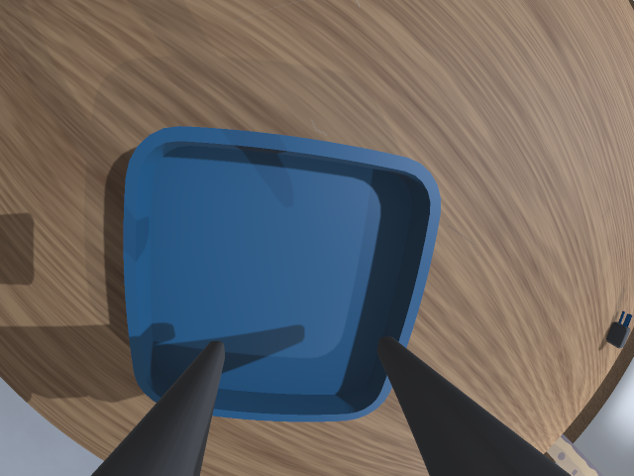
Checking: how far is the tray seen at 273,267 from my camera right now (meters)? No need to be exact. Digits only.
0.12
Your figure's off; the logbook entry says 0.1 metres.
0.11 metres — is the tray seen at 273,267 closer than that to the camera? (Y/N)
Y
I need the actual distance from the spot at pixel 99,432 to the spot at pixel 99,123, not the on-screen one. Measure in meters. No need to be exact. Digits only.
0.17
